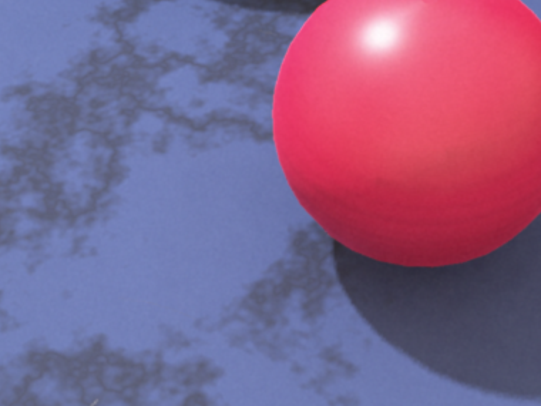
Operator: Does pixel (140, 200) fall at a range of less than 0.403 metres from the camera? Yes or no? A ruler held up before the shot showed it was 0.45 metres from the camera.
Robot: No.
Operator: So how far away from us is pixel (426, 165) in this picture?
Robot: The depth is 0.366 metres.
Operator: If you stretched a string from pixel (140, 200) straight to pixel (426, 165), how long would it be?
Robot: I get 0.119 metres.
